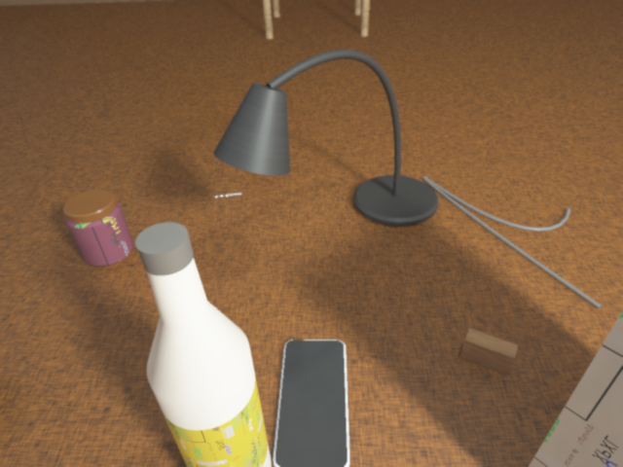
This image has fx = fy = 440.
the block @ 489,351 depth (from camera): 51 cm
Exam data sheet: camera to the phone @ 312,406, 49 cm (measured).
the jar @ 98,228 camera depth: 65 cm
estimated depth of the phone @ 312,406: 49 cm
